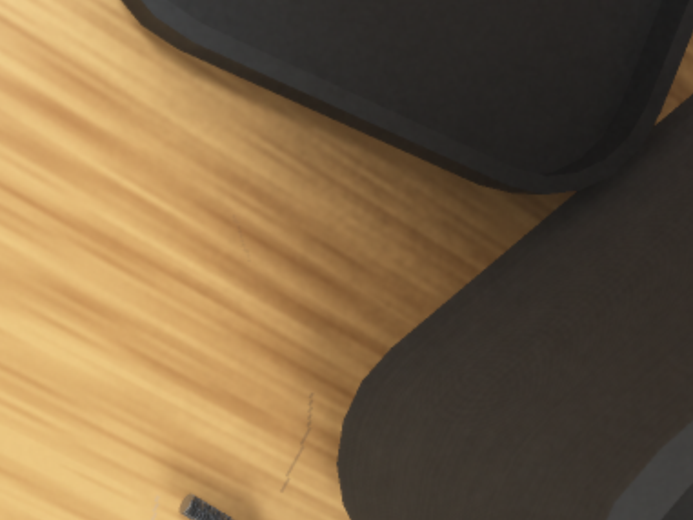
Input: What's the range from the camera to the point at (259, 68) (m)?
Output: The point at (259, 68) sits about 0.201 metres away.
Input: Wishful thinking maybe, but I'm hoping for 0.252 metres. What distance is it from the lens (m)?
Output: About 0.201 metres.
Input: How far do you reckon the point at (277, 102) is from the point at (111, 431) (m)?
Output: It comes to 0.077 metres.
